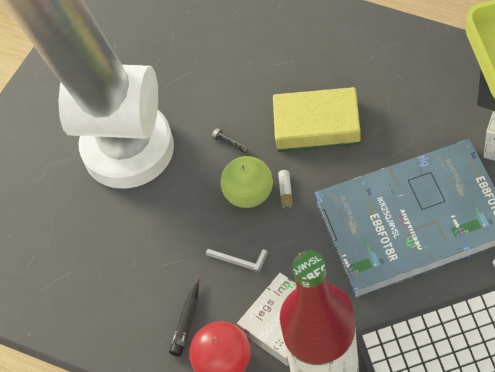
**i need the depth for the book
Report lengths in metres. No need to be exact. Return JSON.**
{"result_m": 1.4}

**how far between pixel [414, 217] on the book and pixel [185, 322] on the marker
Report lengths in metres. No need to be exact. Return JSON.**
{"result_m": 0.3}

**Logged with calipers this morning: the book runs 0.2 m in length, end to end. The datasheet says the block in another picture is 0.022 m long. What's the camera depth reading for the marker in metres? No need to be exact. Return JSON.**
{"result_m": 1.2}

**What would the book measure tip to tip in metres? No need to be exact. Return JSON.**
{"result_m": 0.2}

